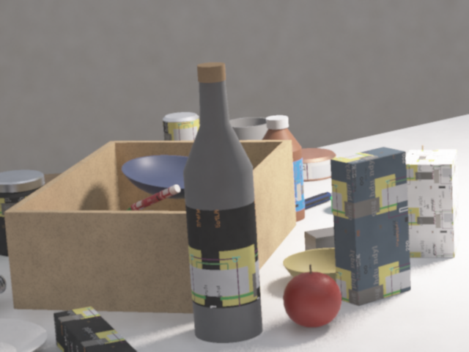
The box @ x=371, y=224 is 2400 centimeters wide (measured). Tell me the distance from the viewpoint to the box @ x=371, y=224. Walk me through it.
2400 centimeters can't be right, so I'll go by the picture.
Actual span ≈ 9.0 cm
Edge pixels: (333, 228), (408, 224)
Span in the image = sqrt((408 - 333)^2 + (228 - 224)^2) = 75 px
Focal length ≈ 1600 px
Depth = focal length * actual span / span in the image = 1600 * 9.0 / 75 = 192.0 cm
